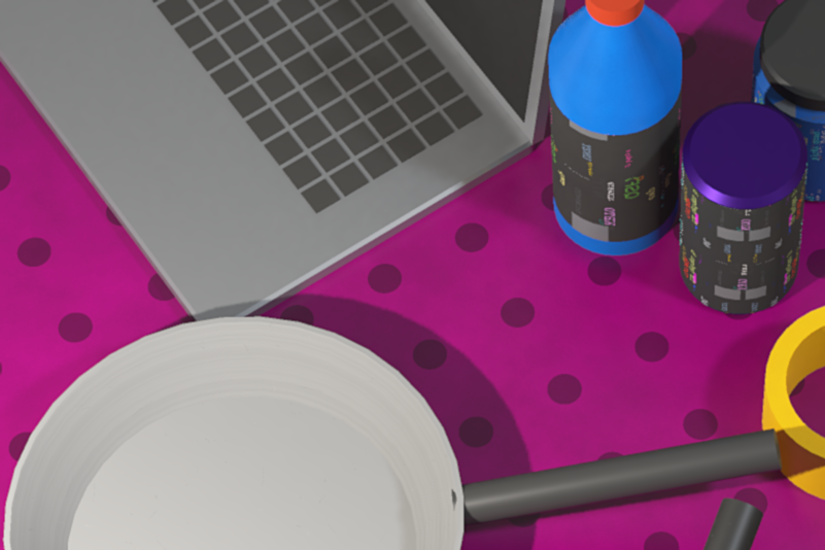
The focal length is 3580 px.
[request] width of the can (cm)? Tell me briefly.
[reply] Looks like 6 centimetres.
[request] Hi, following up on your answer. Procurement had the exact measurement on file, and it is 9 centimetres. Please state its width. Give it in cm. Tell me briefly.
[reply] 9 centimetres wide.
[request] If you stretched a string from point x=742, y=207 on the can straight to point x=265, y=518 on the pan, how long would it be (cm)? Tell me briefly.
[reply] Straight line: 43 centimetres.
